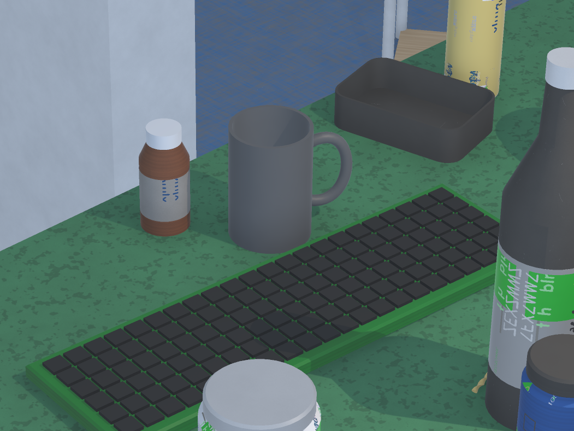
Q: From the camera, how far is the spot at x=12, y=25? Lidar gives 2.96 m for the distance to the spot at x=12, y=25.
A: You said it's 2.96 m.
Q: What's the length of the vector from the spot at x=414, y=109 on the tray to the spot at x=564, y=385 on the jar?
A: It comes to 0.63 m.
